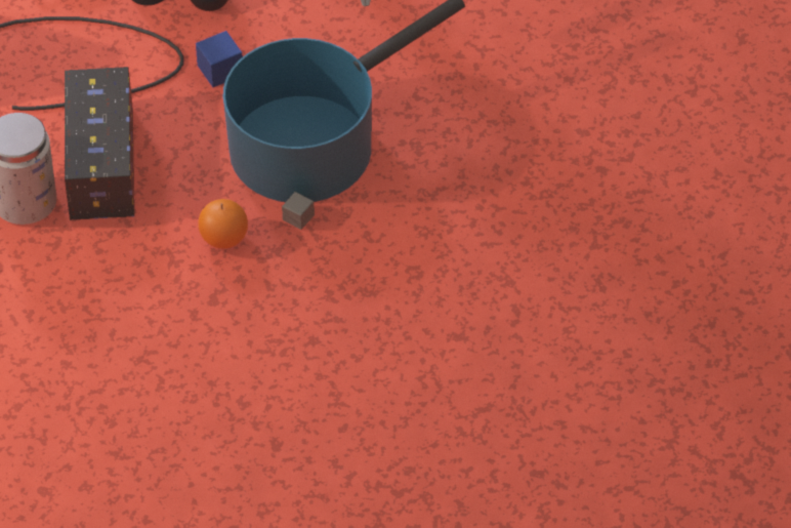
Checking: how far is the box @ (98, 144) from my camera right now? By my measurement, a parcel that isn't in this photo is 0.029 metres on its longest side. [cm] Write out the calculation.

True span: about 21.1 cm
Endpoints: (97, 69), (100, 218)
Span in pixels = sqrt((100 - 97)^2 + (218 - 69)^2) = 149 px
Focal length: about 3530 px
Distance = focal length * true span / span in pixels = 3530 * 21.1 / 149 = 499.9 cm
